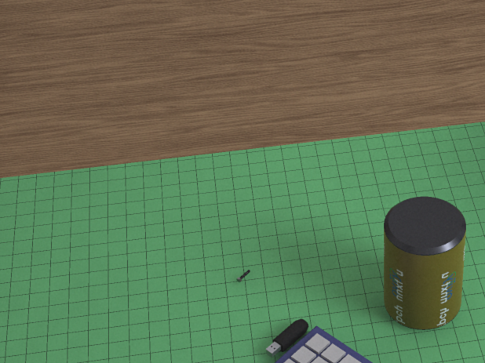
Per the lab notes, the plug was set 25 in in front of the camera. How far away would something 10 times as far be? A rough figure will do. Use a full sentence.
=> Going by the figure you gave, it's 250 in.
